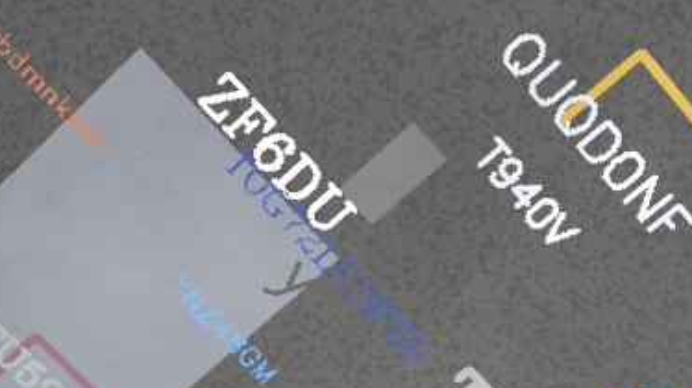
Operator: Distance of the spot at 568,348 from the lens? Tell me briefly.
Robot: Relative to the camera, the spot at 568,348 sits at a depth of 7.9 in.
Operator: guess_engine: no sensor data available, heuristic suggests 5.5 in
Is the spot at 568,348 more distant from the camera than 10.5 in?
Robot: no
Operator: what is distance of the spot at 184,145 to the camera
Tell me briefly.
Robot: The camera sees the spot at 184,145 at a depth of 7.4 in.
